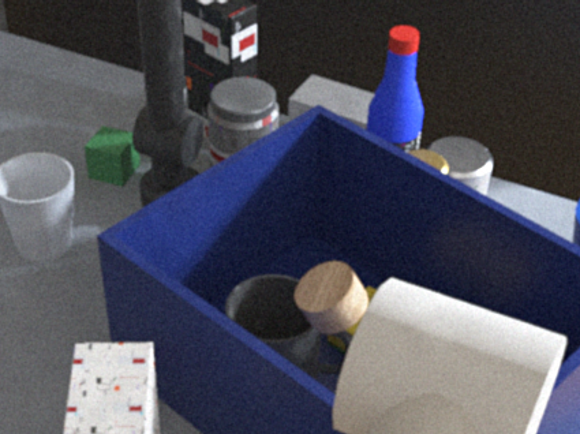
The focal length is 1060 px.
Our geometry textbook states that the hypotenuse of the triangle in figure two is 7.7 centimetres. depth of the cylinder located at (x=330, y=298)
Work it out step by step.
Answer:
Physical span ≈ 5.6 cm
Opposite edges: (305, 314), (358, 279)
Span in pixels = √((358 - 305)² + (314 - 279)²) = 64 px
Distance from the camera = focal length · physical span / span in pixels = 1060 · 5.6 / 64 = 92.8 cm
